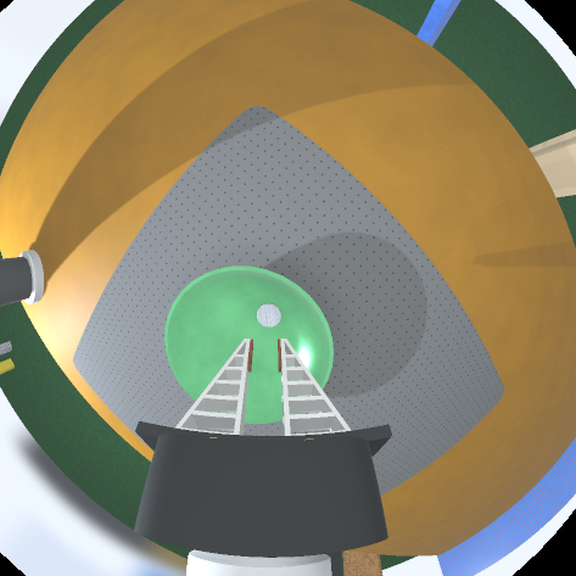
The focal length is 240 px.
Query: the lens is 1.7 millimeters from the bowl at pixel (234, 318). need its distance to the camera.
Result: About 214 millimeters, going by the photo. Is 1.7 millimeters a typo?
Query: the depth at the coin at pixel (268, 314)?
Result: 208 millimeters
